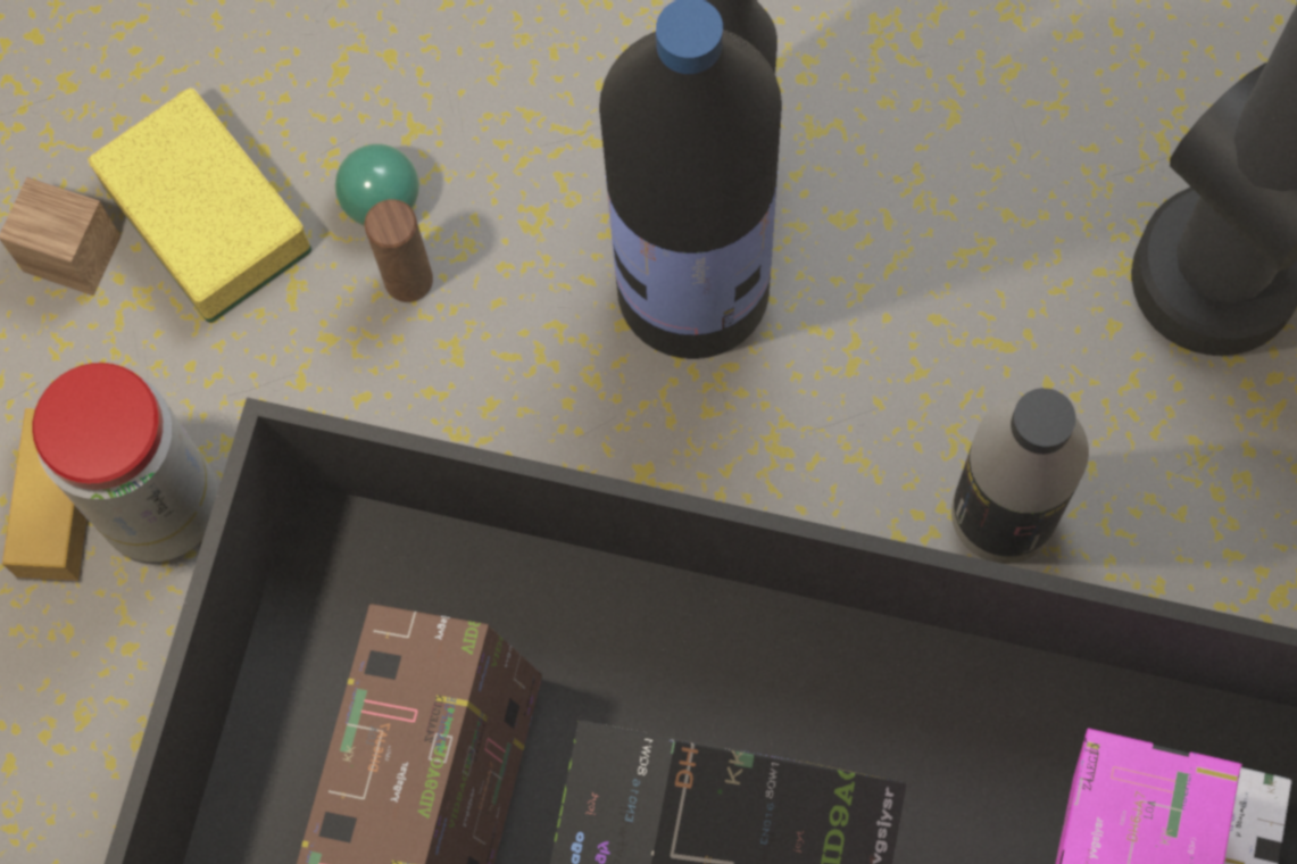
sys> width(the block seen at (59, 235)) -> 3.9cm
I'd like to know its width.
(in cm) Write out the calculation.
Physical size = 3.9 cm (from the question)
No estimate is needed, so the answer is 3.9 cm.
